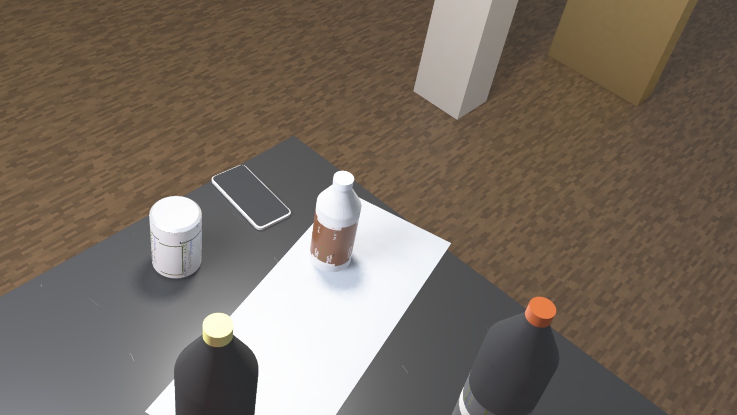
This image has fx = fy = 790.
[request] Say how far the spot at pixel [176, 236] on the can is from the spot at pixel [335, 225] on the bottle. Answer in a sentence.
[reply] It's about 23 cm.
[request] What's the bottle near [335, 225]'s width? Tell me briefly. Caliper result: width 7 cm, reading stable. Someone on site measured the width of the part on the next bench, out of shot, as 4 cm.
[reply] According to the information above, 7 cm.
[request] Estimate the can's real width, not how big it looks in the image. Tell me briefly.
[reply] 8 cm
